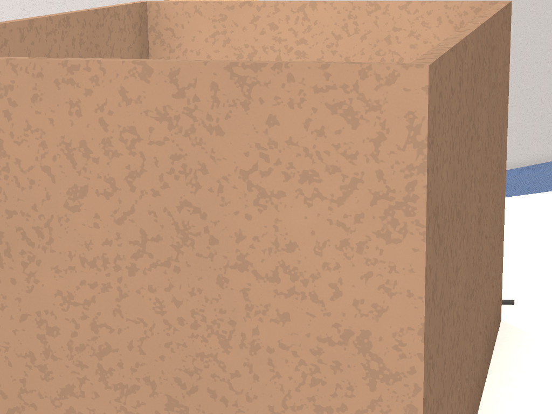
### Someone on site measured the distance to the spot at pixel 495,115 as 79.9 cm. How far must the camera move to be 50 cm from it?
29.9 cm

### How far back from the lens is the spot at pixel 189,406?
52.8 cm

